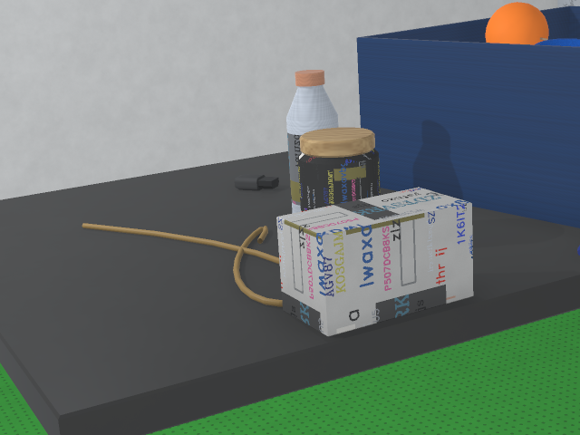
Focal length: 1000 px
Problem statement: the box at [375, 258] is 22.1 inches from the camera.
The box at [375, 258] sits 22.1 inches from the camera.
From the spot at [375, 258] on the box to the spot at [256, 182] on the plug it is 13.5 inches.
